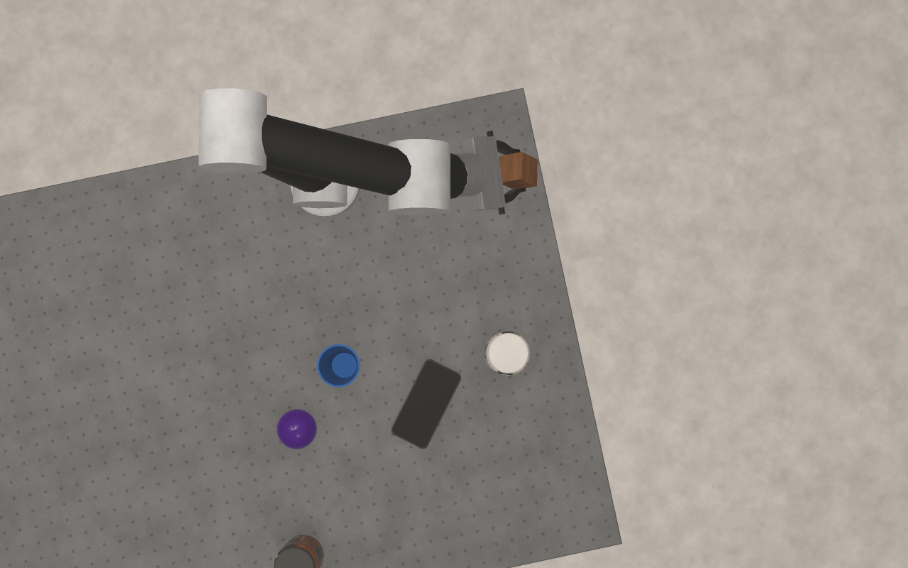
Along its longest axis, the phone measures 0.14 m.
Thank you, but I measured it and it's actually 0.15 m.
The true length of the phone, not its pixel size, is 0.15 m.
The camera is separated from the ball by 2 m.
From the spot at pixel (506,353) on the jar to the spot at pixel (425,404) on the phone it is 0.23 m.
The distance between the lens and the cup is 2.07 m.
